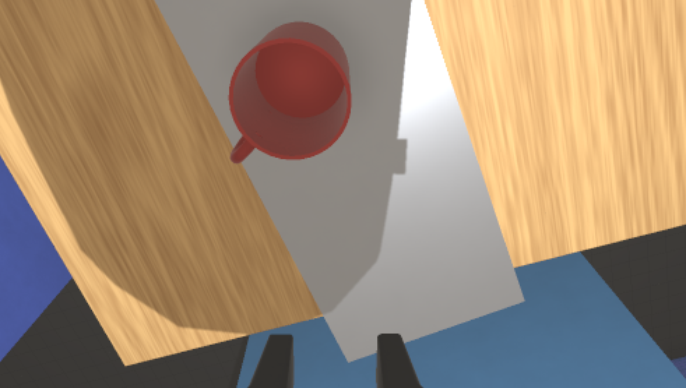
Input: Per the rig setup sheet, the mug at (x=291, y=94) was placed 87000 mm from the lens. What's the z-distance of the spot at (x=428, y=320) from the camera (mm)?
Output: 599 mm.
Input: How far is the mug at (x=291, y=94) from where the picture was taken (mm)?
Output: It looks closer to 500 mm, so I'd double-check that 87000 mm.
